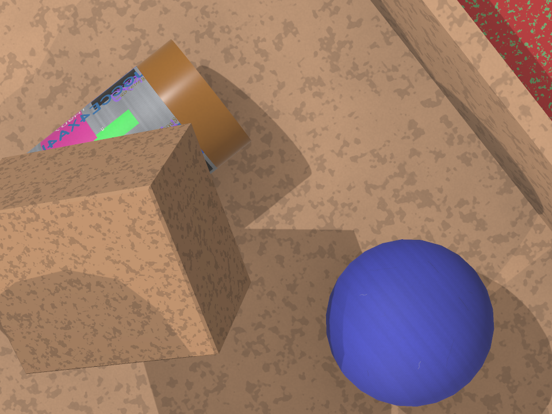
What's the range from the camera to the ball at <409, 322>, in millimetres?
About 368mm
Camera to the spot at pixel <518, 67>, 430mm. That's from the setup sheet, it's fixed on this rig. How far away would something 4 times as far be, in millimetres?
1720mm
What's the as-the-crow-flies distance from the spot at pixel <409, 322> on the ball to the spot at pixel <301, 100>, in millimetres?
About 99mm
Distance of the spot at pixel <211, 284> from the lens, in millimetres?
About 343mm
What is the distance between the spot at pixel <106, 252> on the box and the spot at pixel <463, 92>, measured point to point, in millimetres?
About 139mm
